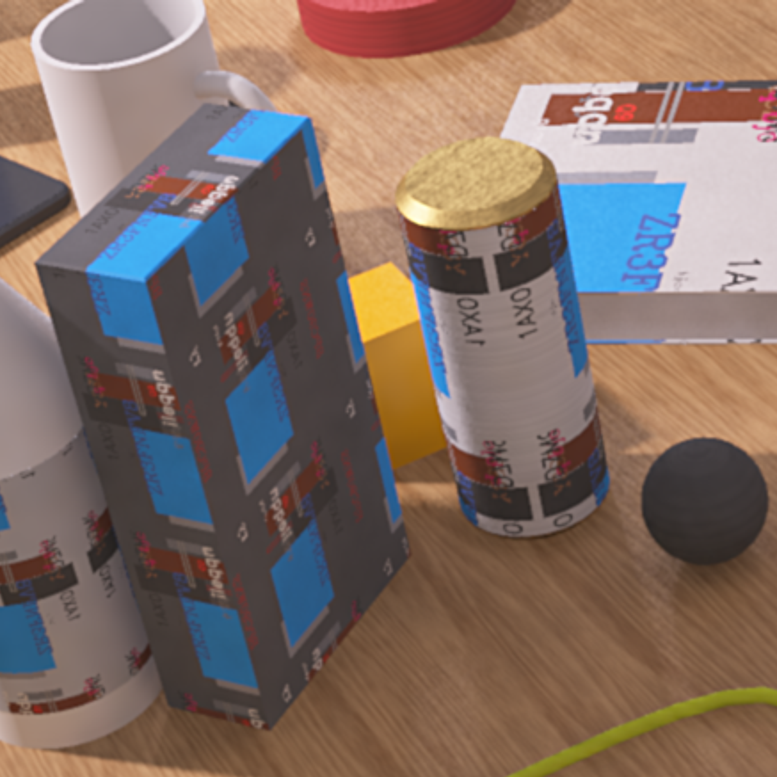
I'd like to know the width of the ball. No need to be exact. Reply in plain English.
4 cm wide.
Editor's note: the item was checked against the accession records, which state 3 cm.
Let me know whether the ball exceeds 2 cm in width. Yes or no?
yes
